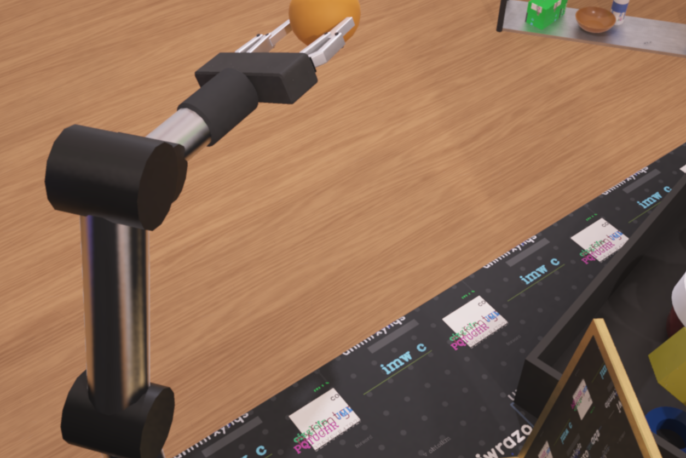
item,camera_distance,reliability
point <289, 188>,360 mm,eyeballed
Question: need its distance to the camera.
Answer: About 2267 mm

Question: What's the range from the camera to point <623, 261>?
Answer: About 879 mm

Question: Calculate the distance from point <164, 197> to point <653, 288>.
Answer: About 601 mm

